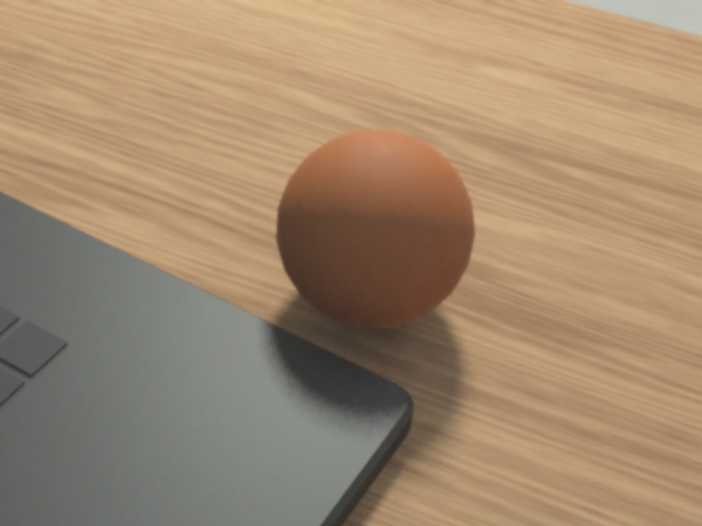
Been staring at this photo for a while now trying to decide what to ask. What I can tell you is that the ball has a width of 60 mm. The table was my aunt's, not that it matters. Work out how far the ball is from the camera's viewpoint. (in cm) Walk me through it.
Physical size = 6.0 cm (from the question)
Edge pixels: (277, 229), (474, 229)
Size in pixels = 474 - 277 = 197 px
Focal length ~ 1160 px
Distance = focal length * physical size / size in pixels = 1160 * 6.0 / 197 = 35.3 cm
